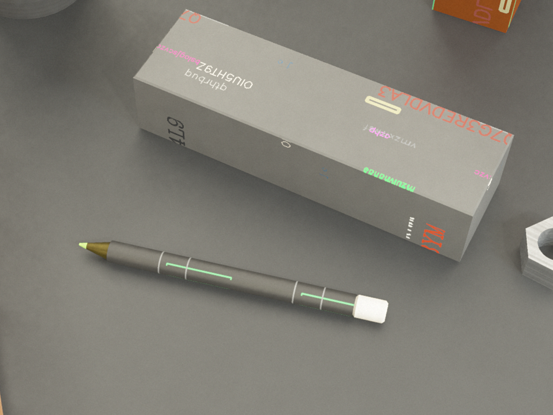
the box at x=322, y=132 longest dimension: 163 mm
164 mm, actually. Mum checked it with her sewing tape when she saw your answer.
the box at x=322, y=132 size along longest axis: 164 mm
